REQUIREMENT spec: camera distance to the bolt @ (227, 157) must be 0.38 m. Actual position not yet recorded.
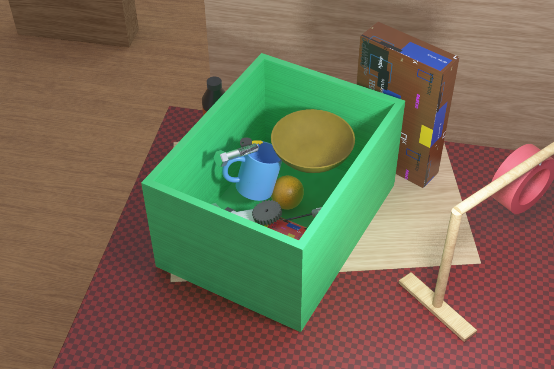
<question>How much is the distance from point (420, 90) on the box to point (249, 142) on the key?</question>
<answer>about 0.33 m</answer>
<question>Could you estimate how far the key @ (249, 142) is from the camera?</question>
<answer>about 1.56 m</answer>
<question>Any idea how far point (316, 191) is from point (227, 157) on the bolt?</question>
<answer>about 0.26 m</answer>
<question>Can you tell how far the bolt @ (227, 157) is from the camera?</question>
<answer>about 1.49 m</answer>
